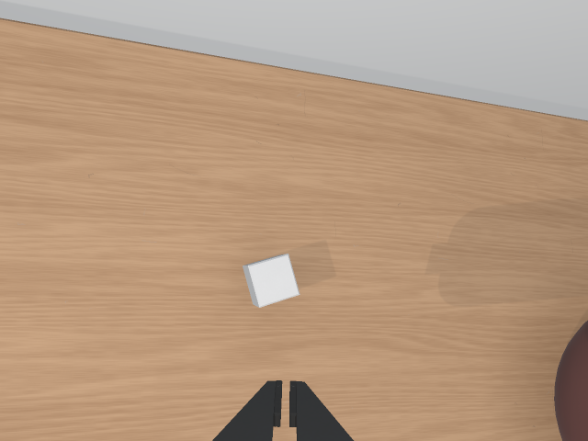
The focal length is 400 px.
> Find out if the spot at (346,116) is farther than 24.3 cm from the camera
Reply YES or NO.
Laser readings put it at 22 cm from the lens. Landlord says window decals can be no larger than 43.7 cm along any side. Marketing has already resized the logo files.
NO
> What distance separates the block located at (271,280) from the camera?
It's 17.9 cm away.
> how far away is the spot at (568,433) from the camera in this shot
19.6 cm.
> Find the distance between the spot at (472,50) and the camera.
The depth is 53.6 cm.
